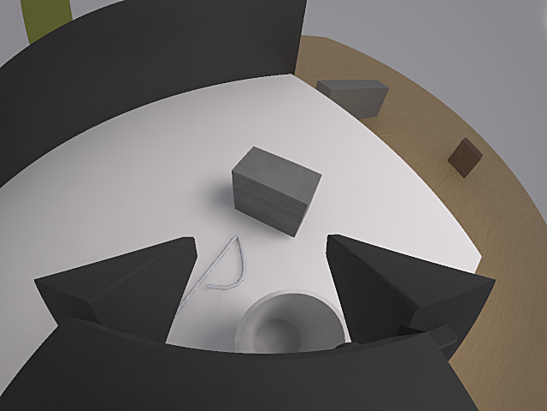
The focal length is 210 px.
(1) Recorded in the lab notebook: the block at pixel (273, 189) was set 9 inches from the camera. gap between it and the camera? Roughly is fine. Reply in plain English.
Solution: The depth of the block at pixel (273, 189) is 9 inches.
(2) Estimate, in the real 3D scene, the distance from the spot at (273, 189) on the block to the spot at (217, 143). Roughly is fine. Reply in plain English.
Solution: The 3D distance between the spot at (273, 189) on the block and the spot at (217, 143) comes to 8 inches.
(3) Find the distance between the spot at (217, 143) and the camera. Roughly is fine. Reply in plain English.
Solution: The spot at (217, 143) sits 15 inches from the camera.
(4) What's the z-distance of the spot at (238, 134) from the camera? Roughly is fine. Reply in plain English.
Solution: The spot at (238, 134) has a depth from the camera of 16 inches.
